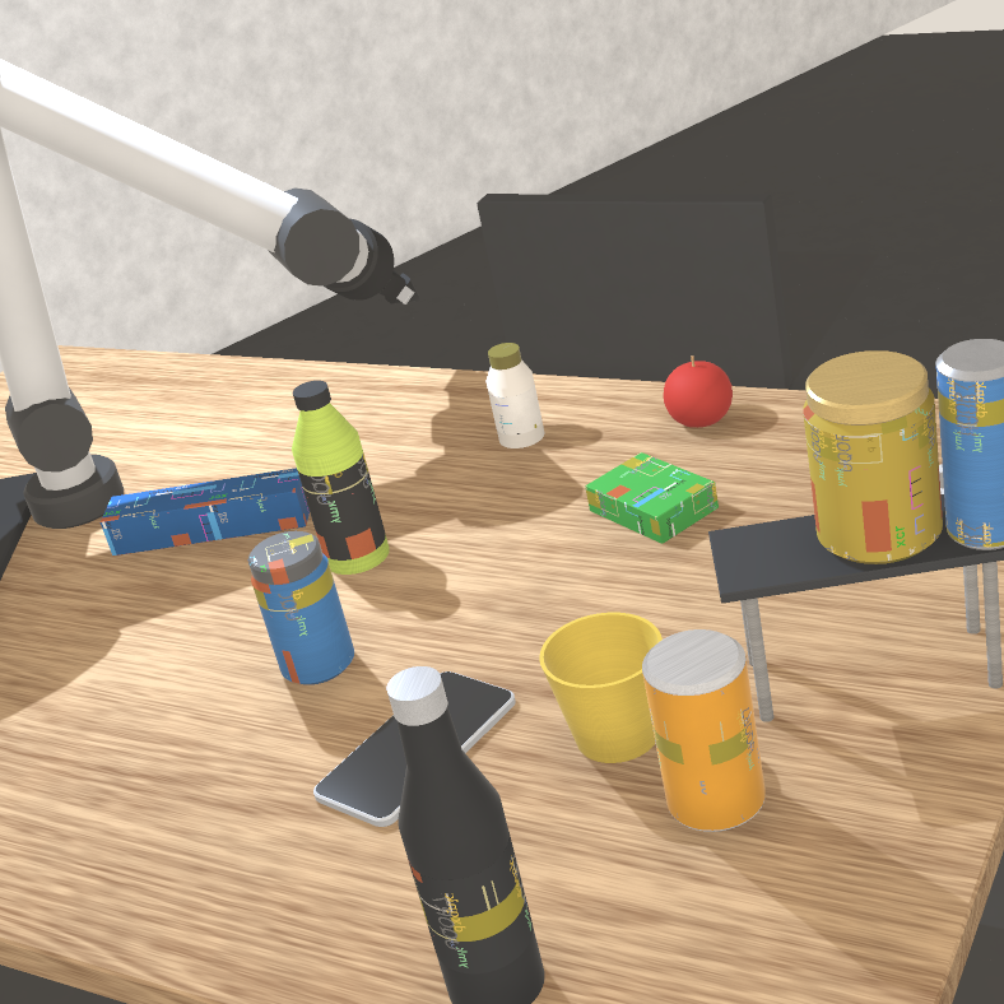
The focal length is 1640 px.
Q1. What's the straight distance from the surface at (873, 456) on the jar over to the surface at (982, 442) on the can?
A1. Somewhere around 6.9 centimetres.

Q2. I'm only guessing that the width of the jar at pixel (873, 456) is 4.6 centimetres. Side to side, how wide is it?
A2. 8.1 centimetres, roughly.

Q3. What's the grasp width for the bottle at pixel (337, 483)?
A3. 5.7 centimetres, roughly.

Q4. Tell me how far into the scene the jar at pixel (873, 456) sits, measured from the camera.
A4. Maybe 104.6 centimetres.

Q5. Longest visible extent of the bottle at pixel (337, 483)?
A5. Somewhere around 17.7 centimetres.

